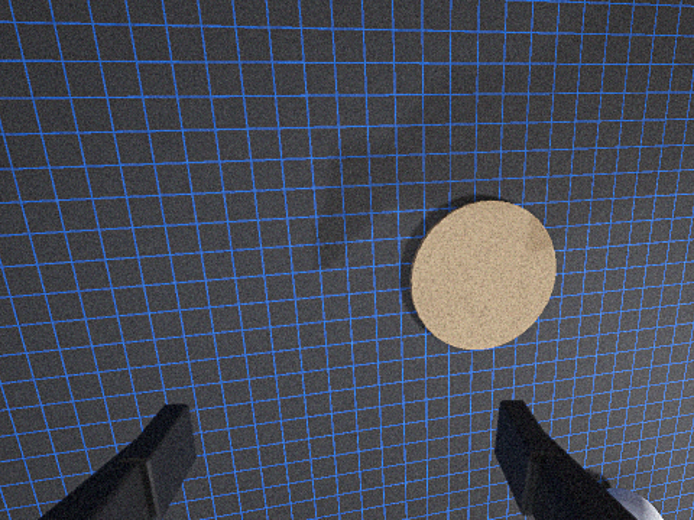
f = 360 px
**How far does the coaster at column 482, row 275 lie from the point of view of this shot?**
19.5 centimeters

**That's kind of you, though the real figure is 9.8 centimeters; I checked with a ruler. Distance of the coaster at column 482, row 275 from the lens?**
9.8 centimeters

